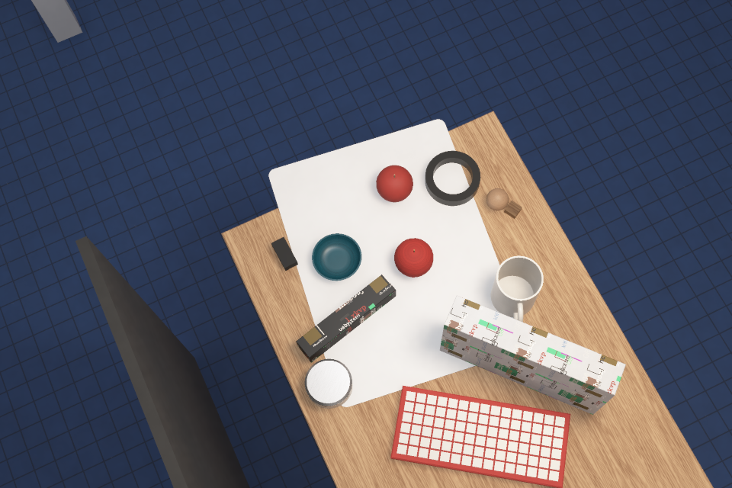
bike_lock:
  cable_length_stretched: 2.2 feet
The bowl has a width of 0.3 feet.
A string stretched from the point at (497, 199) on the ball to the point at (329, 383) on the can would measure 1.5 feet.
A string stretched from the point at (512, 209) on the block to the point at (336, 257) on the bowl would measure 1.1 feet.
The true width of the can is 0.3 feet.
